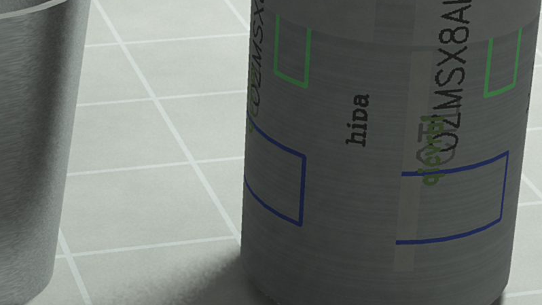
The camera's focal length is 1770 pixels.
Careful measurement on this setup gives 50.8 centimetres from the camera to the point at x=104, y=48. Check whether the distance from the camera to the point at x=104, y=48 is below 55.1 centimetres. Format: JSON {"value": true}
